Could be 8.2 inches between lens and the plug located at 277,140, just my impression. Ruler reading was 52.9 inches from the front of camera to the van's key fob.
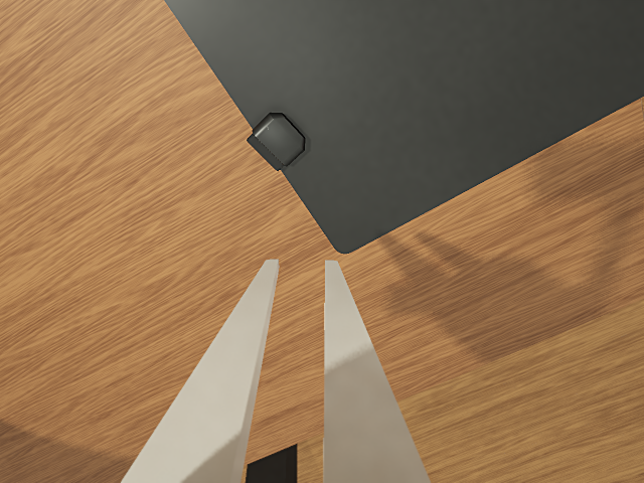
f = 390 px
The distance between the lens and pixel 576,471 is 73.8 inches.
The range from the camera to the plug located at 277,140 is 10.8 inches.
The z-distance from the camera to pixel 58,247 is 12.6 inches.
